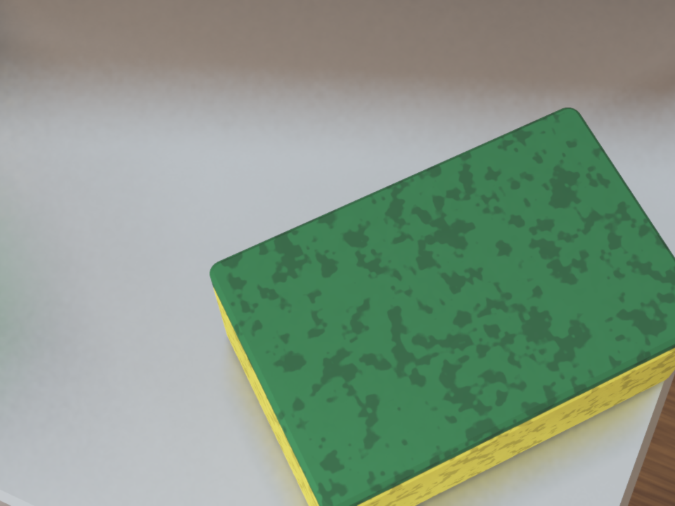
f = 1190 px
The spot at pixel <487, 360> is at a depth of 0.241m.
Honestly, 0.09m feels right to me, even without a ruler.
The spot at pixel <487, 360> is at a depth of 0.241m.
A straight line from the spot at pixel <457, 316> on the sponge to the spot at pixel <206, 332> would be 0.069m long.
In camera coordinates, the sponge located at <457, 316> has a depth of 0.245m.
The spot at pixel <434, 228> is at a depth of 0.253m.
